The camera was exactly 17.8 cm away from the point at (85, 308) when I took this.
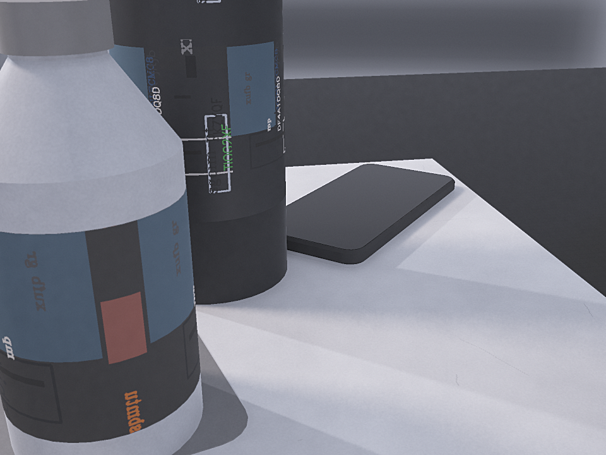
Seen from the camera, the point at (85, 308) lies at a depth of 17.8 cm.
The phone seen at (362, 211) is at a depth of 38.8 cm.
